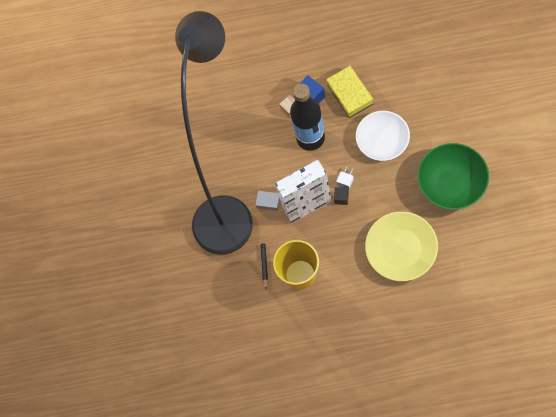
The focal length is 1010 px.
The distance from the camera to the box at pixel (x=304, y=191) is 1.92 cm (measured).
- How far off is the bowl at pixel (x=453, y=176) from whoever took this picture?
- about 2.04 metres
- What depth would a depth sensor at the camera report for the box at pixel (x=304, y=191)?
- About 1.92 metres, going by the photo. Is 1.92 cm a typo?
